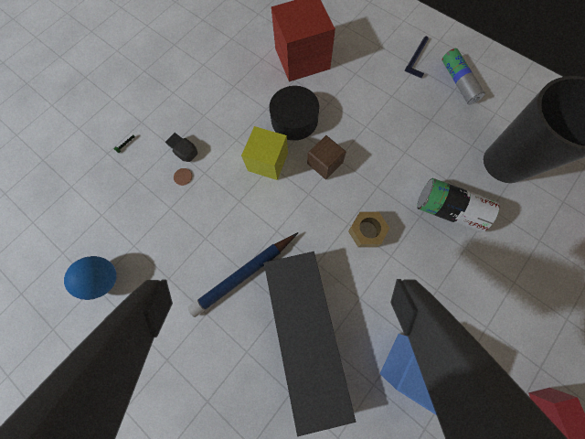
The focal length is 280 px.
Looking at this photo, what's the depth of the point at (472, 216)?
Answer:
10.1 inches.
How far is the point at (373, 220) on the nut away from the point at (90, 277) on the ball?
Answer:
10.4 inches.
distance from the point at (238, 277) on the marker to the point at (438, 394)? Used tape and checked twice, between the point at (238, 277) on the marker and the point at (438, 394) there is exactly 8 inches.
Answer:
8 inches.
